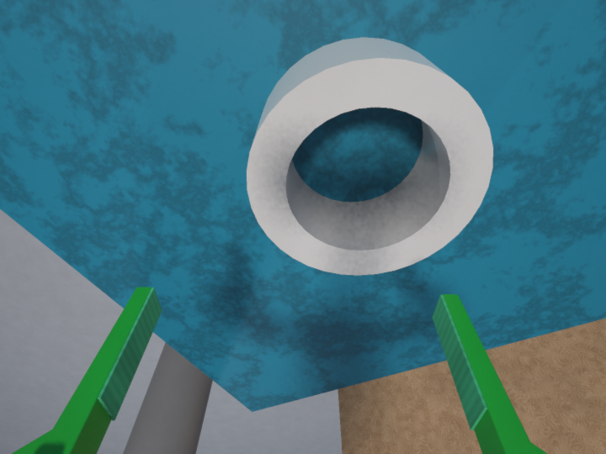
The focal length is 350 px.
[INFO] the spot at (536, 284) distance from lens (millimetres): 268
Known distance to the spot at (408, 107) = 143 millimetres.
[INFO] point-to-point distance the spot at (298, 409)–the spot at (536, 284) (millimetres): 2038
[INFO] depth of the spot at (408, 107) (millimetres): 143
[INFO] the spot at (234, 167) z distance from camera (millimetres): 213
